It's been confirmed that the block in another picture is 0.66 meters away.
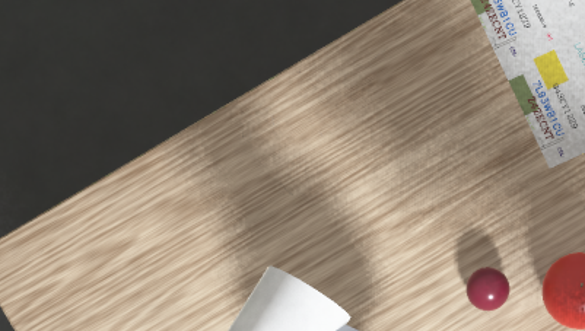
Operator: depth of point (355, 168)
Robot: Around 4.9 meters
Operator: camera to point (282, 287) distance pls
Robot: Around 4.48 meters
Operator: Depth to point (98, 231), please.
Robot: Around 4.89 meters
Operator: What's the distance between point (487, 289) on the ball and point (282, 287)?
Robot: Around 0.4 meters
